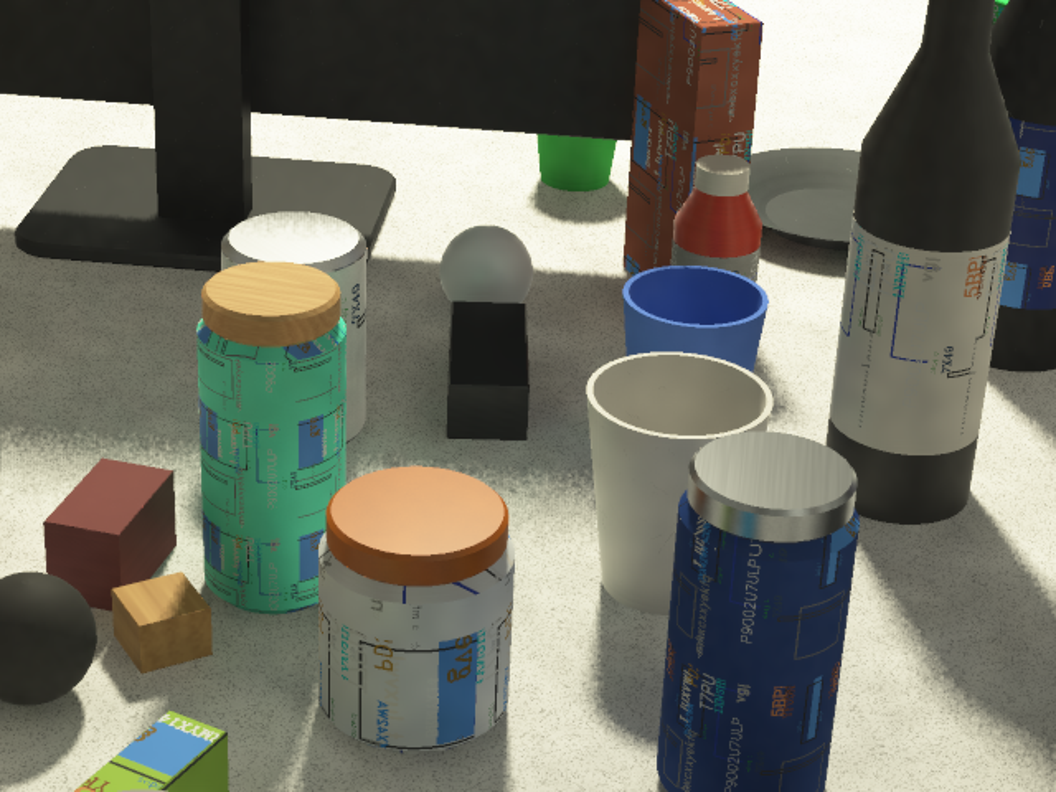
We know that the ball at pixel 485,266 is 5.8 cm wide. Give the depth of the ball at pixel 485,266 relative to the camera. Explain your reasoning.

True span = 5.8 cm (given)
Endpoints: (441, 262), (532, 264)
Span in pixels = sqrt((532 - 441)**2 + (264 - 262)**2) = 91 px
Focal length ~ 2210 px
Distance from the camera = focal length * true span / span in pixels = 2210 * 5.8 / 91 = 140.9 cm
